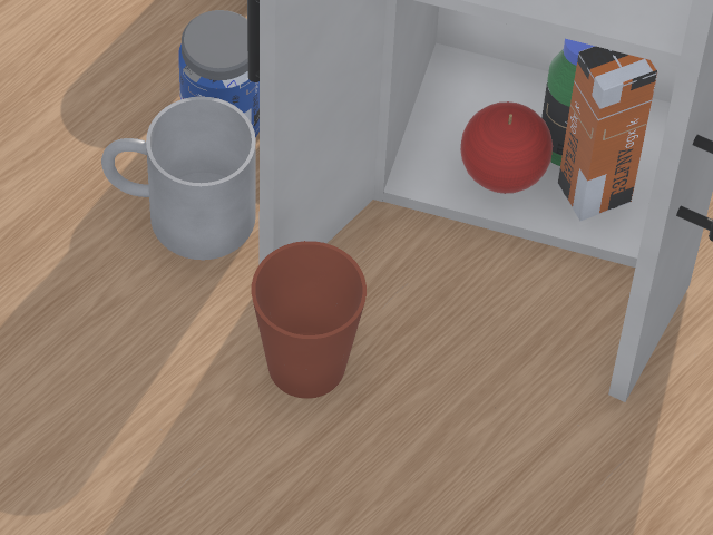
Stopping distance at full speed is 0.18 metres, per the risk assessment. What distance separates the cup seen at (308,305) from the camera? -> The cup seen at (308,305) is at a depth of 2.11 metres.
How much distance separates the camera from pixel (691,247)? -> The camera sees pixel (691,247) at a depth of 2.09 metres.
